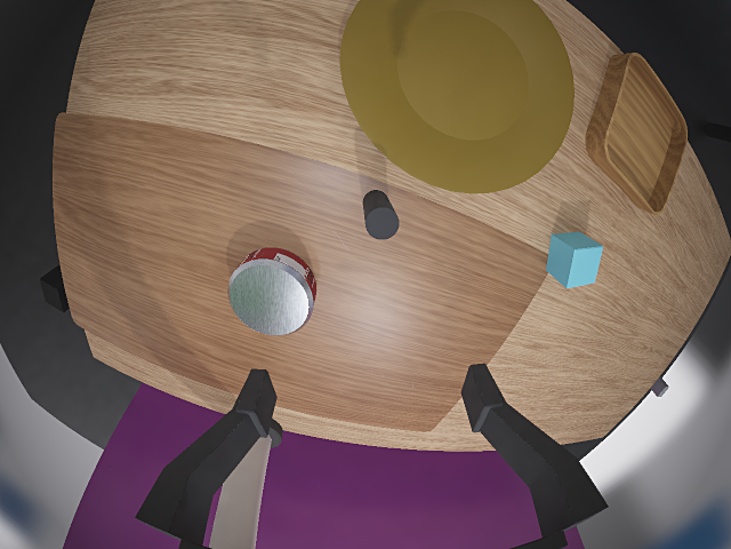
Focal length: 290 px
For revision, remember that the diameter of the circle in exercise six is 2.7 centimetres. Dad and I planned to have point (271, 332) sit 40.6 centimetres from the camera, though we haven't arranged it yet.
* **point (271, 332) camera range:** 27.1 centimetres.
